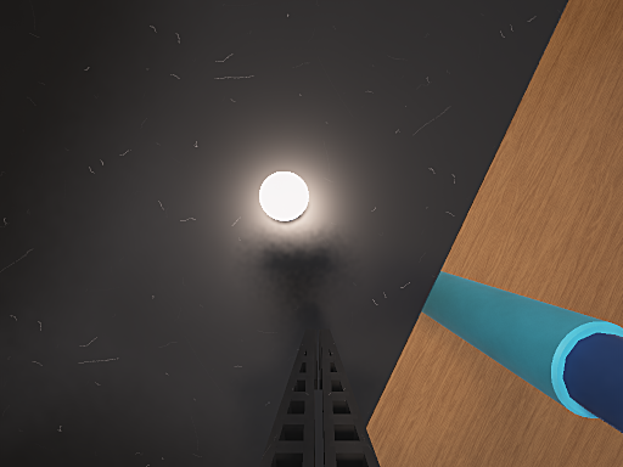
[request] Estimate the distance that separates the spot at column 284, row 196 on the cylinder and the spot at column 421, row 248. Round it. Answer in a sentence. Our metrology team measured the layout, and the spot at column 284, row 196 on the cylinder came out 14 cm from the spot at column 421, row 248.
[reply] The distance from the spot at column 284, row 196 on the cylinder to the spot at column 421, row 248 is 14 cm.
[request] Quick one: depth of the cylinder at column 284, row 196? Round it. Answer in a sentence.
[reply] The distance between the lens and the cylinder at column 284, row 196 is 24 cm.
